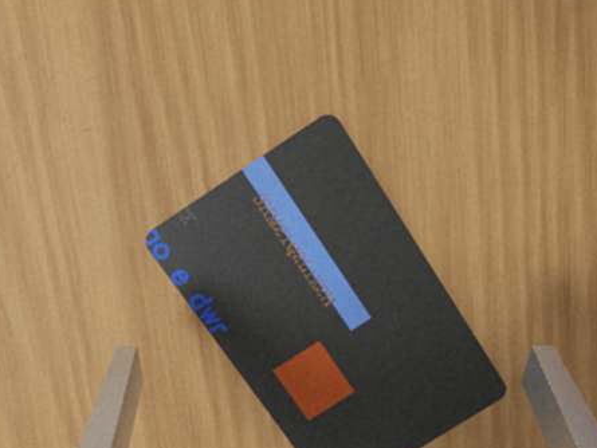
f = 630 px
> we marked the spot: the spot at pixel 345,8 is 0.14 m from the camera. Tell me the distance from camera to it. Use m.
0.14 m
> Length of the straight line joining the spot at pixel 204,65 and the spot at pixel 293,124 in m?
0.024 m
